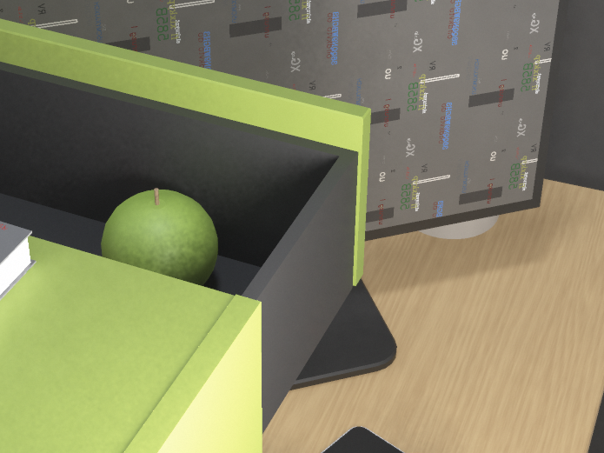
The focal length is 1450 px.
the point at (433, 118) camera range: 117.3 centimeters
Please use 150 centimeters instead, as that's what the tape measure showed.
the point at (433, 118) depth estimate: 150 centimeters
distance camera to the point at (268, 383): 96.6 centimeters
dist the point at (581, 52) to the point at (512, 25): 40.4 centimeters
